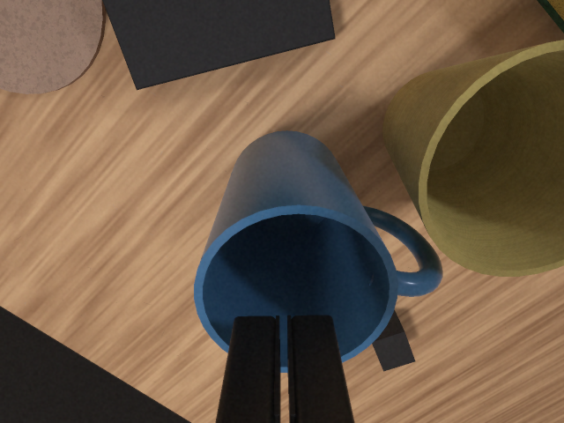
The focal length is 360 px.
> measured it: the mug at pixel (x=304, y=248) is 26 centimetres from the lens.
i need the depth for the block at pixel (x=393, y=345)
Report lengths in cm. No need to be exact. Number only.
30
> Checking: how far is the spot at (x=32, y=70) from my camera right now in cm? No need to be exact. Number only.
23
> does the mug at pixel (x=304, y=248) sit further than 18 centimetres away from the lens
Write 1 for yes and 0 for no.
1
